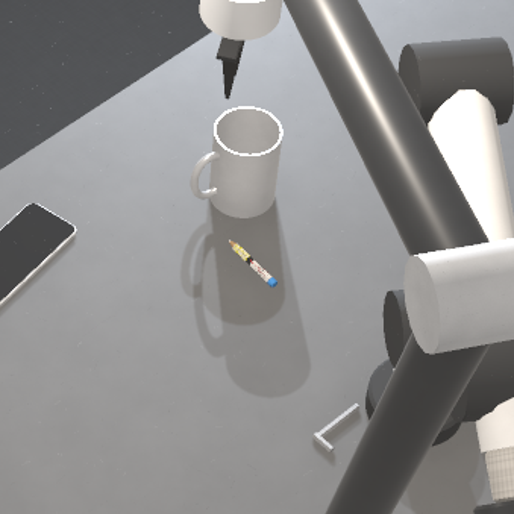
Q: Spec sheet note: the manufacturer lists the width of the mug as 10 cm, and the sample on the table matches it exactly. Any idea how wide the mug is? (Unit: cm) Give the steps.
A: Actual span = 10.0 cm (from the question)
So the width is 10.0 cm.
